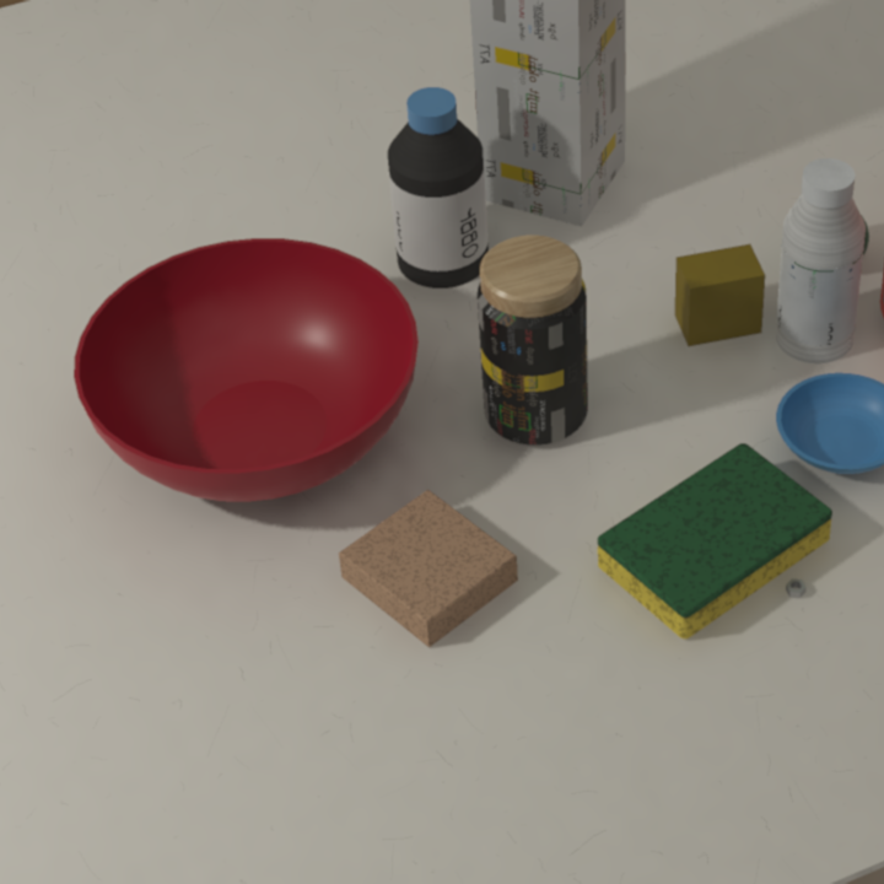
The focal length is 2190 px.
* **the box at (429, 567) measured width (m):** 0.08
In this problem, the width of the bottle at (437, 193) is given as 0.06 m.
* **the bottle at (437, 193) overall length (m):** 0.14
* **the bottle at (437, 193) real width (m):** 0.06
